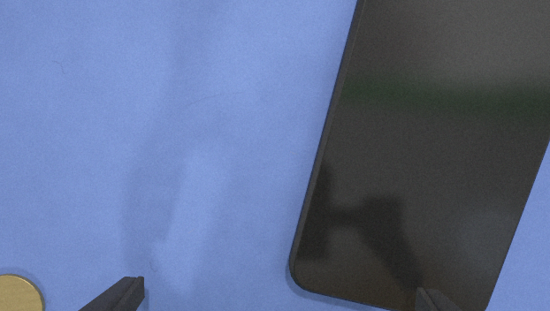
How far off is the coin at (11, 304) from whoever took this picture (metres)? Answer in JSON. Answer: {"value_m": 0.148}
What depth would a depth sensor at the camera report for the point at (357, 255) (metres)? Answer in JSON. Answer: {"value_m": 0.138}
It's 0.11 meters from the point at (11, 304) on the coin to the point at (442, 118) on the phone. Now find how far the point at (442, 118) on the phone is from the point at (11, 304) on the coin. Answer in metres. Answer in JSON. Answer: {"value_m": 0.11}
